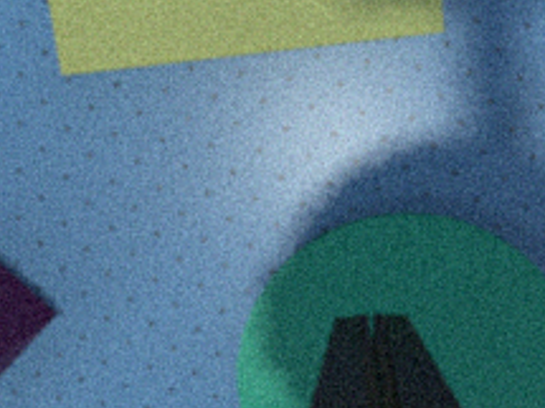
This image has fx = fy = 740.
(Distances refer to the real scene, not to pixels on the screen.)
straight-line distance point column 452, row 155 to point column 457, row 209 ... 1.4 cm
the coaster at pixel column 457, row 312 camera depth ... 18.8 cm
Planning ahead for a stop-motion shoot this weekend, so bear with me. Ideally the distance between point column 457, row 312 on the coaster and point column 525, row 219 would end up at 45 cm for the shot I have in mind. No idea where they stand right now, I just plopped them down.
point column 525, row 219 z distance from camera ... 18.5 cm
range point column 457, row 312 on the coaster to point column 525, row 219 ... 3 cm
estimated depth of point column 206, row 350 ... 20.5 cm
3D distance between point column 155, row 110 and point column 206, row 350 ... 6.6 cm
